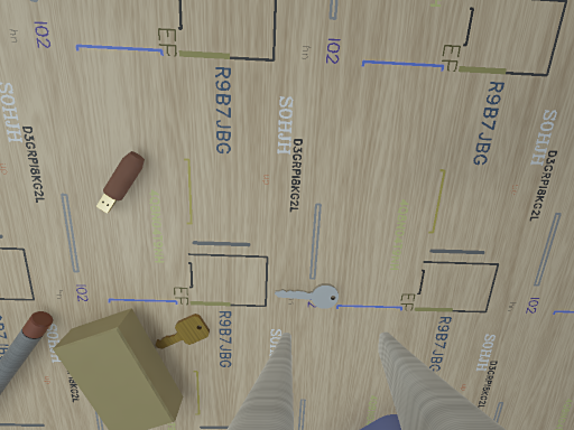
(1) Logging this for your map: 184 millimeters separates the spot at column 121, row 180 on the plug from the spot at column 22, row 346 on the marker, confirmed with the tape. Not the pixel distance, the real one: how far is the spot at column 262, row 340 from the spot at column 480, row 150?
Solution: Measured point to point, the spot at column 262, row 340 and the spot at column 480, row 150 are 258 millimeters apart.
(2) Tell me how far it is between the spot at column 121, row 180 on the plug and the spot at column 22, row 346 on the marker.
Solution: The distance from the spot at column 121, row 180 on the plug to the spot at column 22, row 346 on the marker is 184 millimeters.
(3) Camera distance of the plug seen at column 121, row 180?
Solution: The depth of the plug seen at column 121, row 180 is 262 millimeters.
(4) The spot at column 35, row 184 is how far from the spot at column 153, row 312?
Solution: The vector from the spot at column 153, row 312 to the spot at column 35, row 184 has a length of 147 millimeters.
